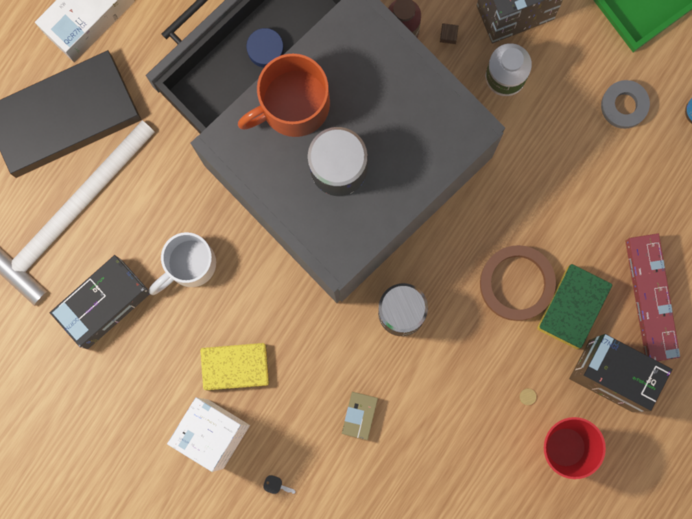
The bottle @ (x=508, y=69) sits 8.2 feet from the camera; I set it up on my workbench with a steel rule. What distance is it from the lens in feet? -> 8.2 feet
